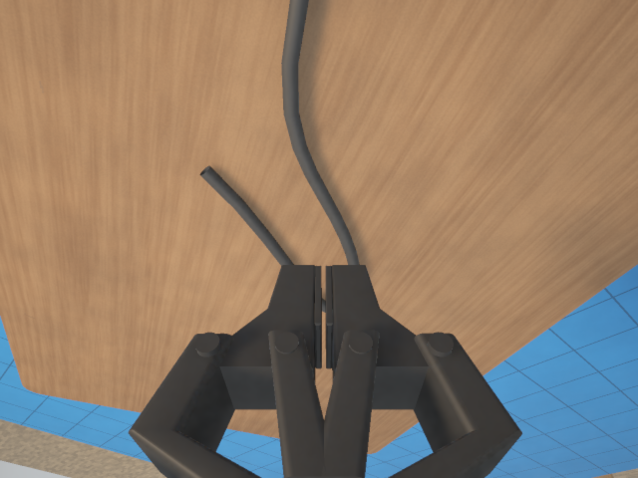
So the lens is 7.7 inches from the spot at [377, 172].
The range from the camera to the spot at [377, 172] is 7.7 inches.
